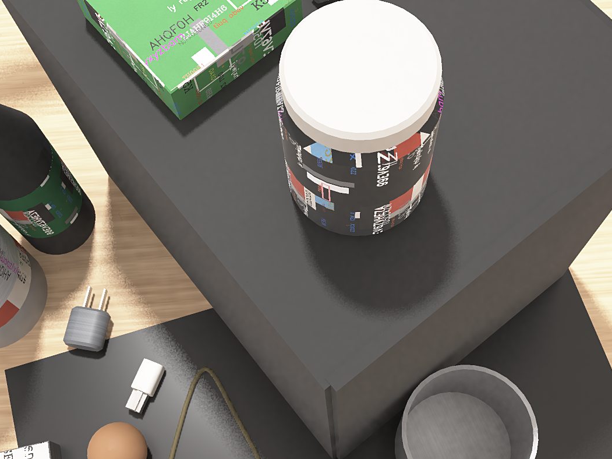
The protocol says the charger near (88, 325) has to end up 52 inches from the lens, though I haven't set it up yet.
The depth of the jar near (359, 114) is 12.8 inches.
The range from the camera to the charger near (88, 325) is 26.6 inches.
